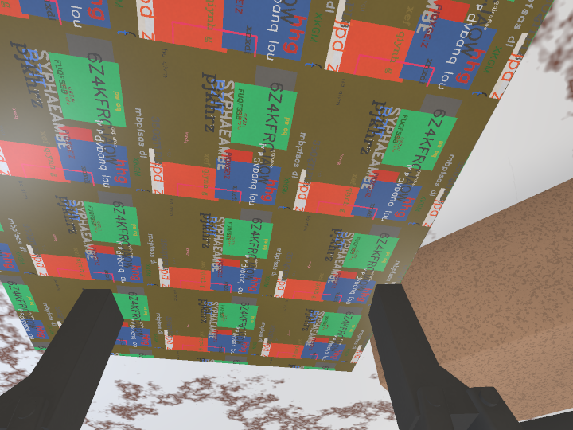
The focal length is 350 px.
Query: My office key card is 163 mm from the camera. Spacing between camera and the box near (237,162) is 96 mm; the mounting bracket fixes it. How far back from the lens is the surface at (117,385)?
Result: 278 mm.
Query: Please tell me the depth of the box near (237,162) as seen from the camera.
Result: 96 mm.
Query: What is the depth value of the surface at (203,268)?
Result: 122 mm.
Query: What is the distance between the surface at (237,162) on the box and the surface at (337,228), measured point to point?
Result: 38 mm.
